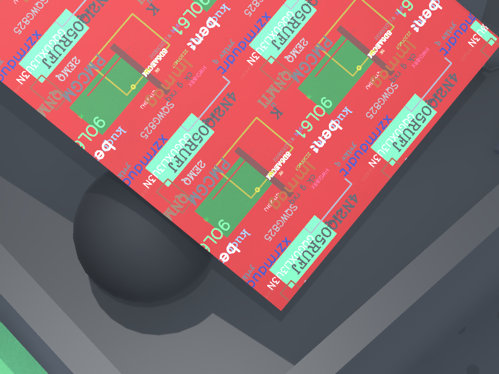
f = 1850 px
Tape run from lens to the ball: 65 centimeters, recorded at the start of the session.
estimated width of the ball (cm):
4.8
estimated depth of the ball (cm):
65
